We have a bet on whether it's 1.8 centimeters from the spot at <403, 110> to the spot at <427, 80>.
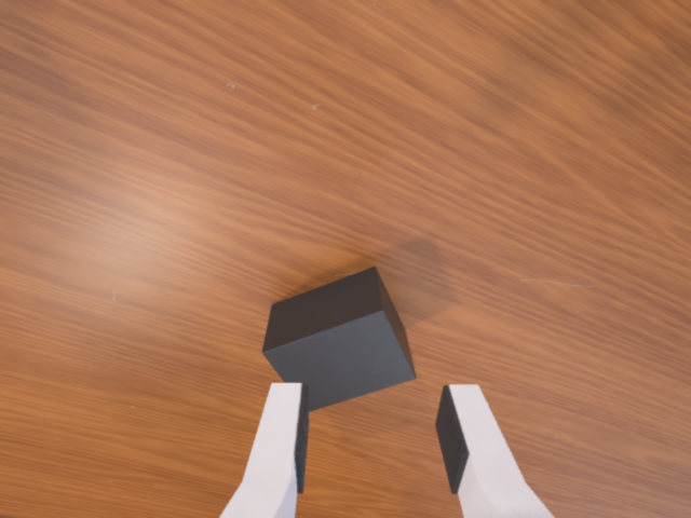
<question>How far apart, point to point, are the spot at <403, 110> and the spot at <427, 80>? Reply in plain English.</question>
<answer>From the spot at <403, 110> to the spot at <427, 80> it is 1.4 centimeters.</answer>
